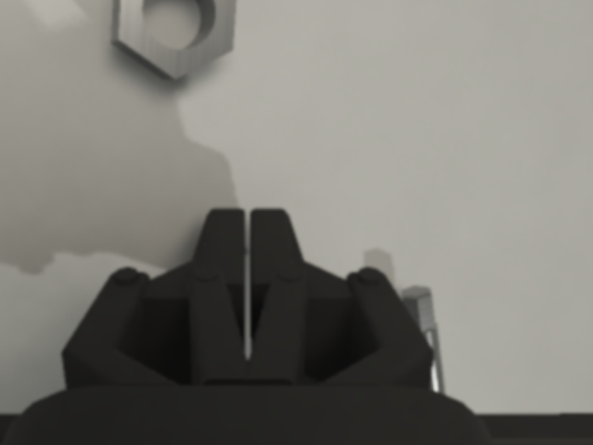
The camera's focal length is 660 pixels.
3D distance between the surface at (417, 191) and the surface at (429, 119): 2 cm
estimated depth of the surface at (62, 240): 15 cm
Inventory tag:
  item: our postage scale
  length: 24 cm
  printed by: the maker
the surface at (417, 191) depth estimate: 19 cm
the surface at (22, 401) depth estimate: 16 cm
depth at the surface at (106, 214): 16 cm
